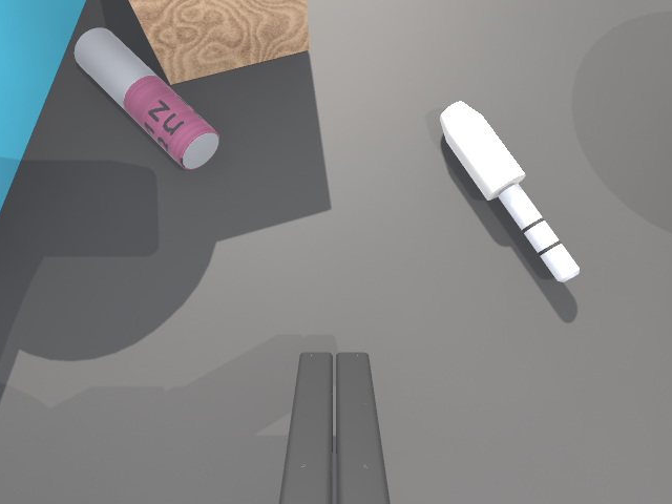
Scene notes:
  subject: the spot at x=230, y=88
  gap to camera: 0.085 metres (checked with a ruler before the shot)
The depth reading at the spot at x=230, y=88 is 0.085 metres.
